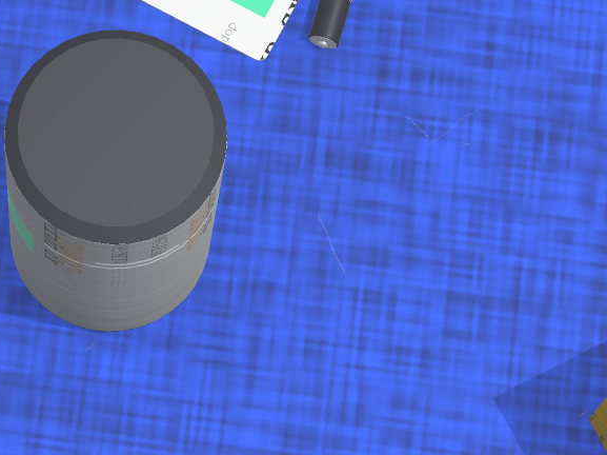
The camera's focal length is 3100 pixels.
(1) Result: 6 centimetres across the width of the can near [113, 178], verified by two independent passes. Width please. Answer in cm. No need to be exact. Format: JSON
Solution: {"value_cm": 6}
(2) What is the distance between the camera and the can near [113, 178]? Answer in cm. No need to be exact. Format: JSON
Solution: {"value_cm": 86}
